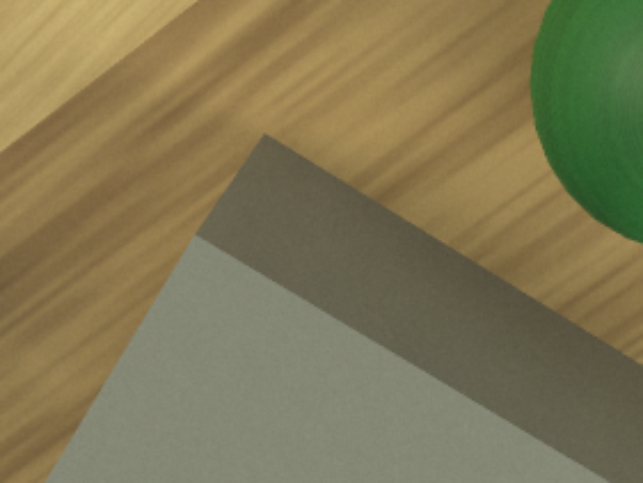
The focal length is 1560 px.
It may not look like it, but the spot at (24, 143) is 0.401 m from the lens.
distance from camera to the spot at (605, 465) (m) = 0.312
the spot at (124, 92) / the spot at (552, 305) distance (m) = 0.12
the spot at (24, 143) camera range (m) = 0.401
